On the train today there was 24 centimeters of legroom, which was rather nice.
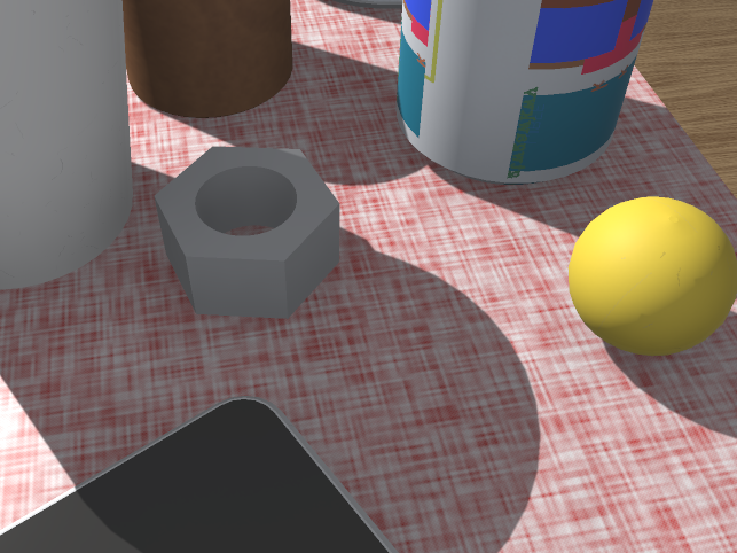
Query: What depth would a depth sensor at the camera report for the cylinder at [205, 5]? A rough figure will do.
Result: about 23 centimeters
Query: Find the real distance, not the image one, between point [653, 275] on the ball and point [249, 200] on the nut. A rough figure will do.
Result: about 10 centimeters
